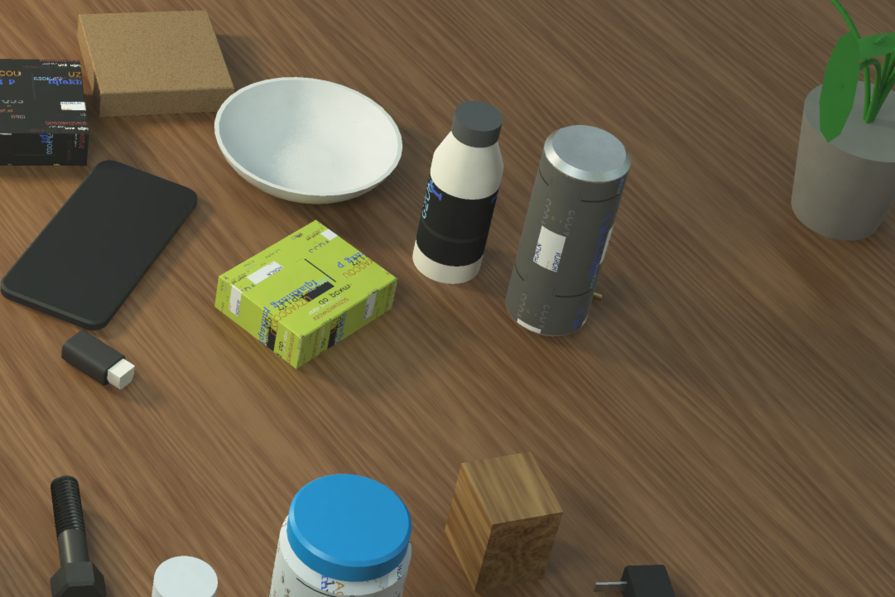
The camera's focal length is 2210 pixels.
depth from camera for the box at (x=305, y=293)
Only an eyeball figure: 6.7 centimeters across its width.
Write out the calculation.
Real size ≈ 9.1 cm
Edges: (245, 330), (364, 255)
Apparent size = √((364 − 245)² + (330 − 255)²) = 141 px
Depth = focal length × real size ÷ apparent size = 2210 × 9.1 ÷ 141 = 142.6 cm
